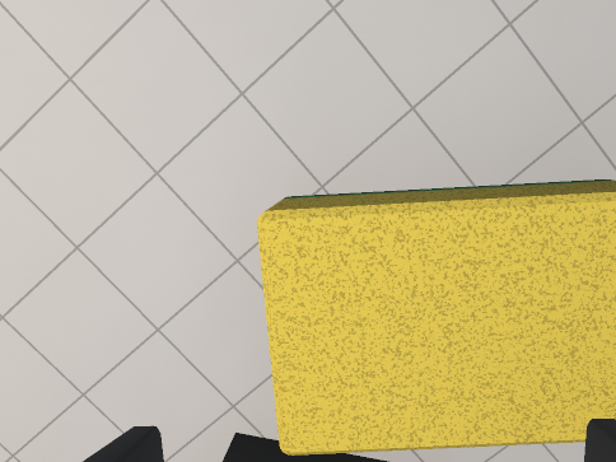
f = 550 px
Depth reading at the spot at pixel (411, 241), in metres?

0.132 m

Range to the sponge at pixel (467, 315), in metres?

0.134 m

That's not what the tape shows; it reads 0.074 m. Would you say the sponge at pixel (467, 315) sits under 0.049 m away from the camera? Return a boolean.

false

